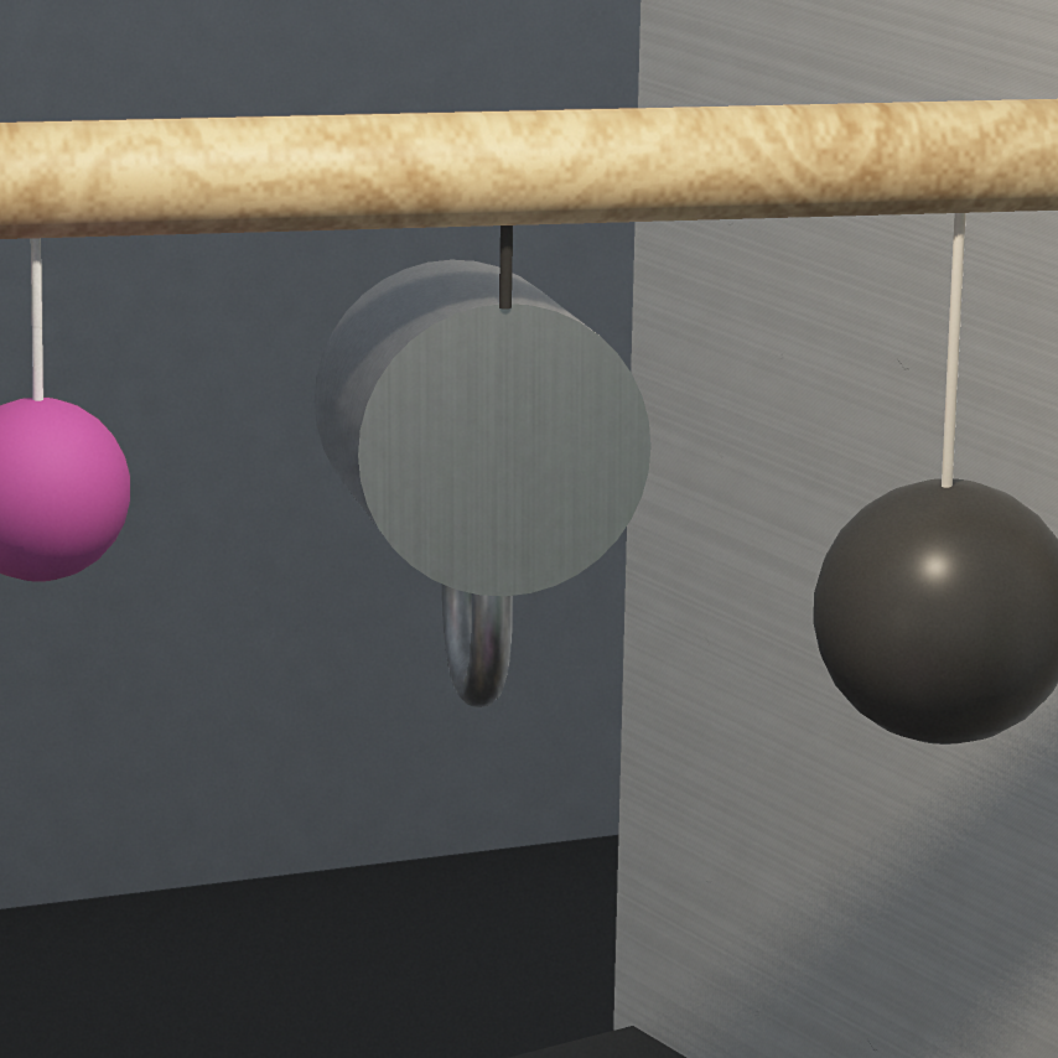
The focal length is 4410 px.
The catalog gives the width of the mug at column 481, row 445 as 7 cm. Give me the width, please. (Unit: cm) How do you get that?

Physical span = 7.0 cm, as given
There's nothing to calculate: the width is 7.0 cm.
